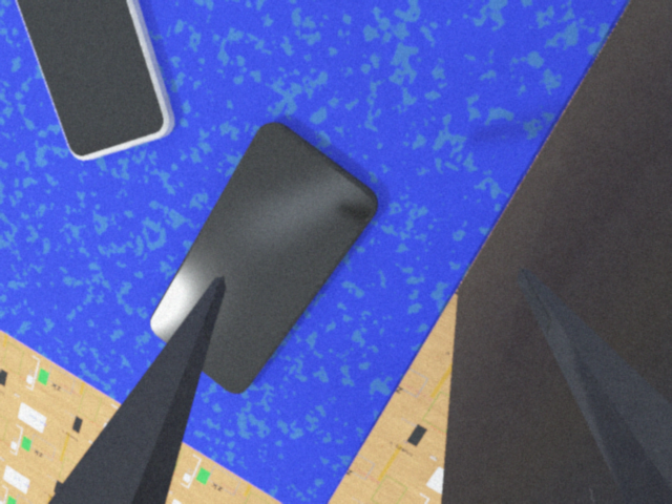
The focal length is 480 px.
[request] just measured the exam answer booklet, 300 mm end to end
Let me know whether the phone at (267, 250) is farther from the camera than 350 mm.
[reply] No.
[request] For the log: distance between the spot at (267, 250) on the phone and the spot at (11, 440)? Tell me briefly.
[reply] Roughly 1449 mm in a straight line.
